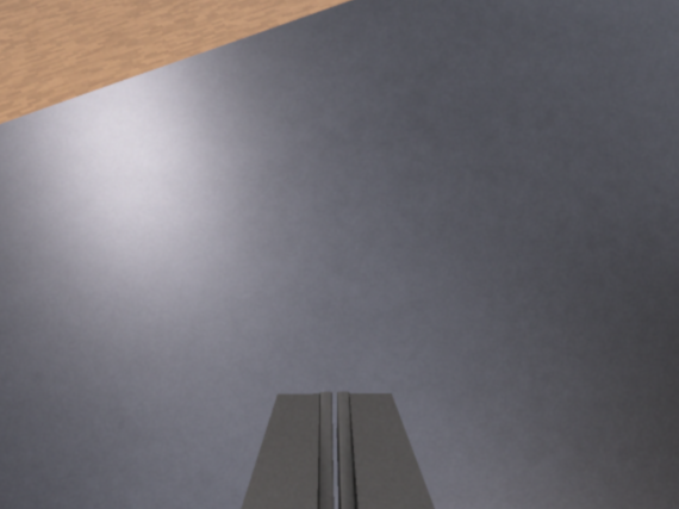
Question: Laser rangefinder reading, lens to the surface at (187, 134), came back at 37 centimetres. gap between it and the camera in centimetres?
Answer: 37 centimetres

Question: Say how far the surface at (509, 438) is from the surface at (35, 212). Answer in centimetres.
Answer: ~24 centimetres

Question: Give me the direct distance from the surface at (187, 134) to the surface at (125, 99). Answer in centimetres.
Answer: ~5 centimetres

